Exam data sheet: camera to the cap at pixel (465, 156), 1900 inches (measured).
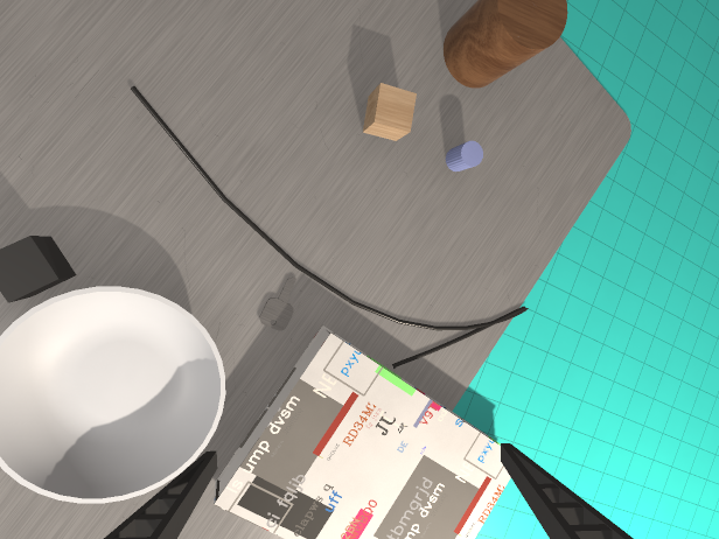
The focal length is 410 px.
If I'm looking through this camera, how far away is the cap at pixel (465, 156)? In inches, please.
Roughly 11.9 inches. The 1900 inches figure must have the wrong number or unit.
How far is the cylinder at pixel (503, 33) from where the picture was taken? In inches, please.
10.2 inches
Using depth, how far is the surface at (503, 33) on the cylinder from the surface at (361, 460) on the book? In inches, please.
11.7 inches
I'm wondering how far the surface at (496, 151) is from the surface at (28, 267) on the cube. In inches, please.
12.9 inches
